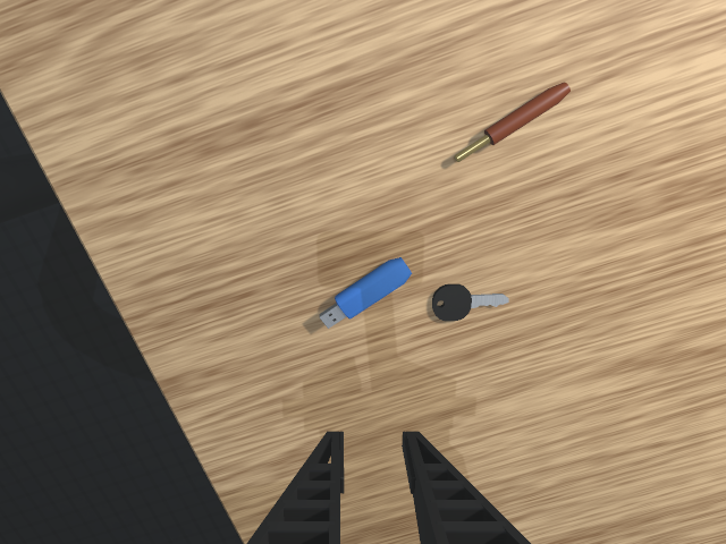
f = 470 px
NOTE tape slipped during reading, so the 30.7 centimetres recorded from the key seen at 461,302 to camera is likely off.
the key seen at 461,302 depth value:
25.5 centimetres.
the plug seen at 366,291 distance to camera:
24 centimetres.
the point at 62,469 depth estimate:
120.7 centimetres.
